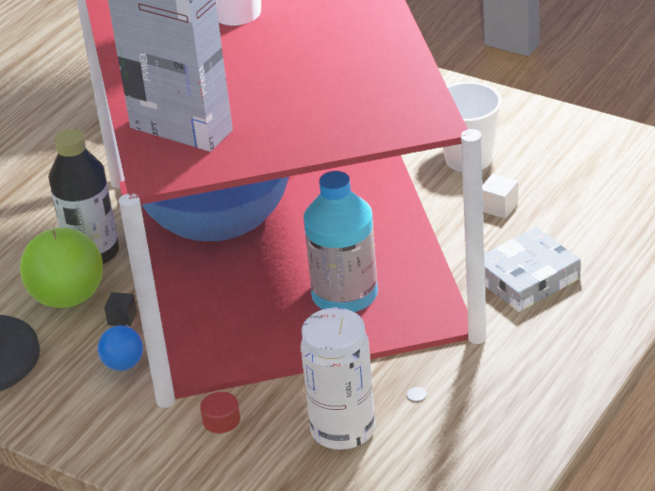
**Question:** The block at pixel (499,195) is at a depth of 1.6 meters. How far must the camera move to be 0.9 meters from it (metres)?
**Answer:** 0.7 meters

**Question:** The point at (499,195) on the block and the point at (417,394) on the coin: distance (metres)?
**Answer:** roughly 0.24 meters

